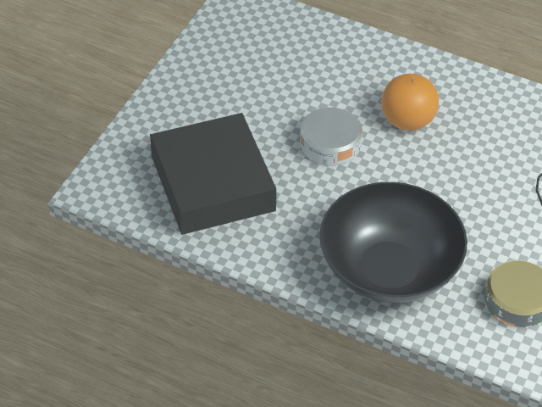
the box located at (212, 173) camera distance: 6 feet
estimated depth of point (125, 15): 10.4 feet
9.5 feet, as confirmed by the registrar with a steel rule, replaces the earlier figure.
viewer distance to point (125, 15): 9.5 feet
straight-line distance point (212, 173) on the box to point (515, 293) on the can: 1.3 feet
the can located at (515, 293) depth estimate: 5.2 feet
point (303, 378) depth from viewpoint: 7.6 feet
